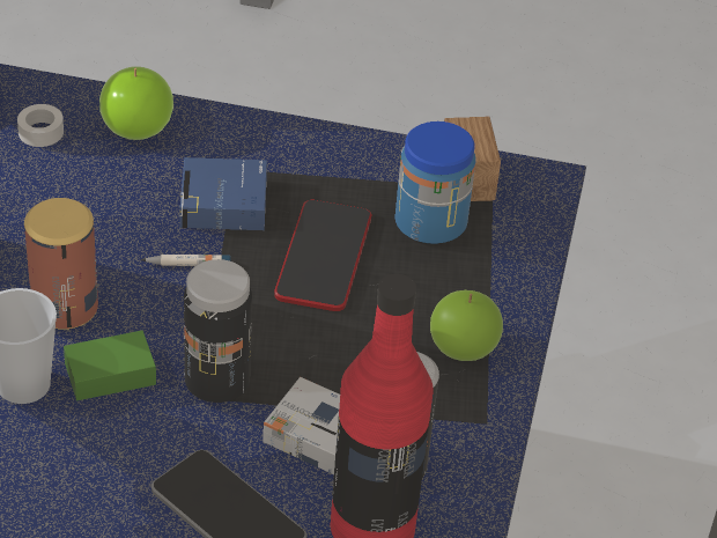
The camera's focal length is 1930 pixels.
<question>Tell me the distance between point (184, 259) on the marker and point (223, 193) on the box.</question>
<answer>9 cm.</answer>
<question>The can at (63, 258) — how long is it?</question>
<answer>13 cm.</answer>
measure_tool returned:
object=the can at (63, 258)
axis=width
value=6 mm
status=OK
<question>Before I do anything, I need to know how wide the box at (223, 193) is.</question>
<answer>9 cm.</answer>
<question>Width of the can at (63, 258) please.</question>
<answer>That 6 mm doesn't fit this picture. I'd estimate 6 cm.</answer>
